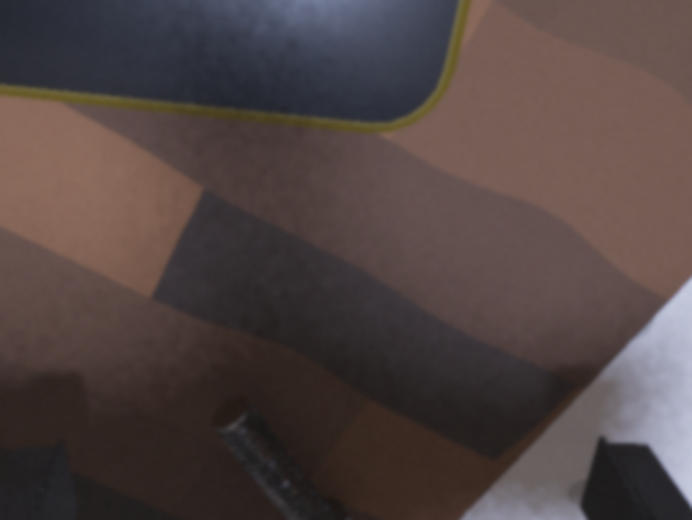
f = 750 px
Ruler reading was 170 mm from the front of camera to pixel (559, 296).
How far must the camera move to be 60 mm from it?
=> 110 mm
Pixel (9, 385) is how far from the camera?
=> 166 mm
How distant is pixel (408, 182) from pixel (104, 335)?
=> 74 mm
